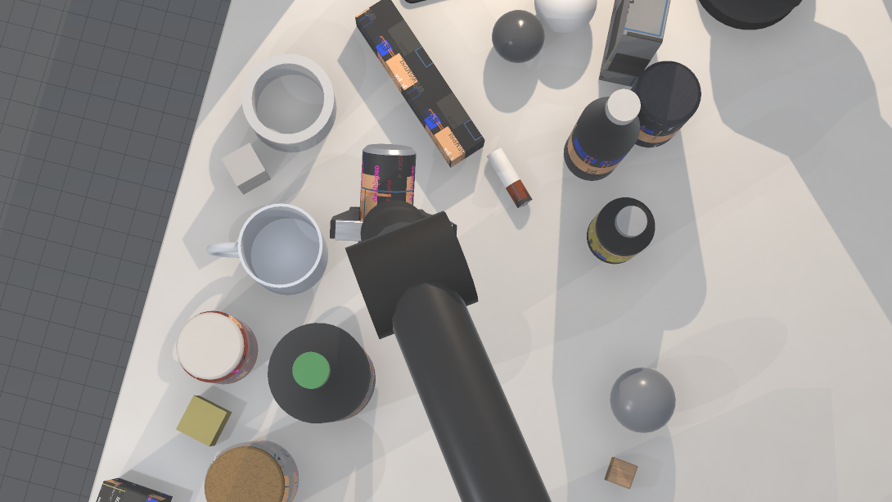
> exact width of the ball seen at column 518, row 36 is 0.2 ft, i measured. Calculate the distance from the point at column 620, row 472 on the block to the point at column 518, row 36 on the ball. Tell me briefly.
1.7 ft
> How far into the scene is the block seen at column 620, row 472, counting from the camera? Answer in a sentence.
The depth is 5 ft.
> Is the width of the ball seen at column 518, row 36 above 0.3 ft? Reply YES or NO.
NO
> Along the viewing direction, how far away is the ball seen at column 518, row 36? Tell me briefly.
5.1 ft.
